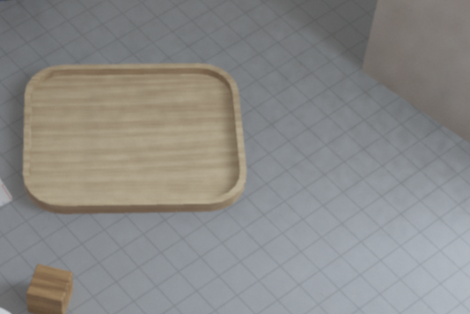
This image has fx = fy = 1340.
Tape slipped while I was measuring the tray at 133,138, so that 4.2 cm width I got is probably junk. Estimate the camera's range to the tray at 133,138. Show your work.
Actual size ≈ 16.4 cm
Edges: (23, 139), (242, 137)
Apparent size = √((242 - 23)² + (139 - 137)²) = 219 px
Distance = focal length × actual size / apparent size = 1340 × 16.4 / 219 = 100.3 cm
